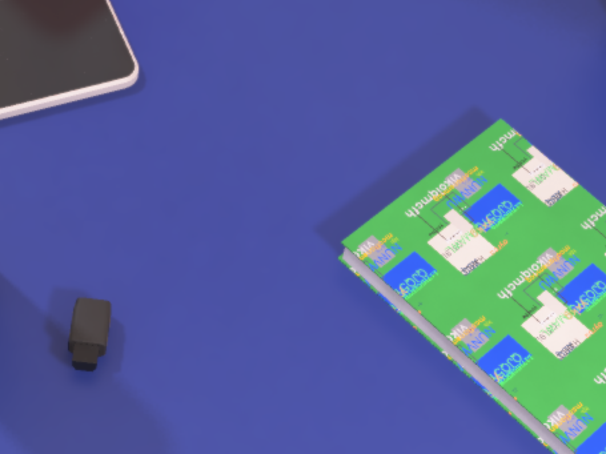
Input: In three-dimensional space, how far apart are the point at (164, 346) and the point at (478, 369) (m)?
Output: Approximately 0.157 meters.
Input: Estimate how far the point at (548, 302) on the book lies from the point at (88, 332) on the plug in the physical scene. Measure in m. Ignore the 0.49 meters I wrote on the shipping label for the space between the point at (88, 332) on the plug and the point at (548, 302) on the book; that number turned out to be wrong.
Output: Approximately 0.233 meters.
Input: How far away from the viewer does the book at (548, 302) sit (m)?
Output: Approximately 1.07 meters.
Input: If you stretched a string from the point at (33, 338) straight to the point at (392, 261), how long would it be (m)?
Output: Approximately 0.185 meters.
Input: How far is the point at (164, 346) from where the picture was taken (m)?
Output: Approximately 1.049 meters.
